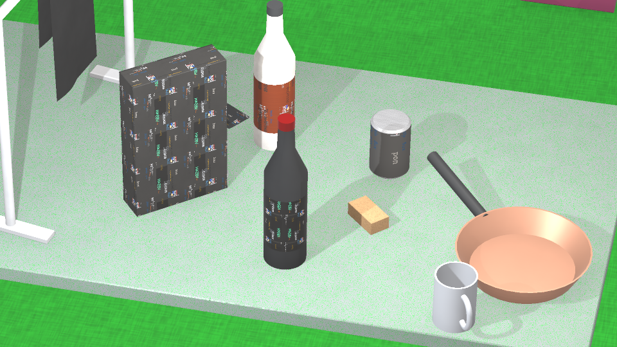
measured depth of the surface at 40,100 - 5.12 m
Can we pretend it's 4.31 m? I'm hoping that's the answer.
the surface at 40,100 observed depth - 5.12 m
